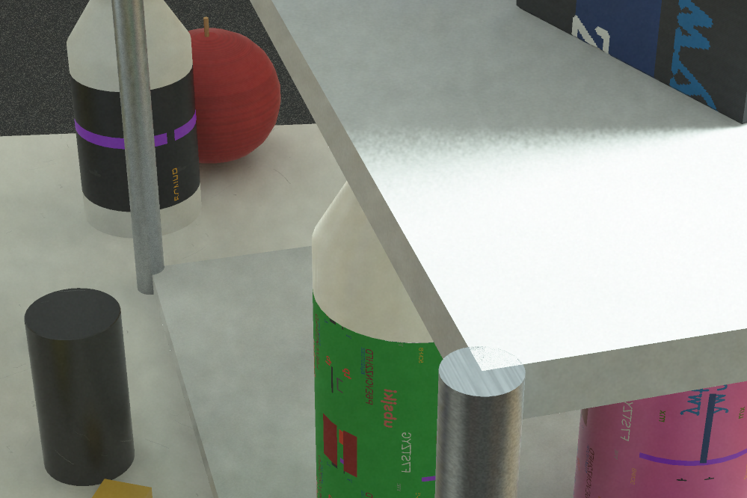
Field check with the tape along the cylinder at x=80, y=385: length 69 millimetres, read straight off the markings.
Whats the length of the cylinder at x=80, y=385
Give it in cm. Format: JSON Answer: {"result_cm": 6.9}
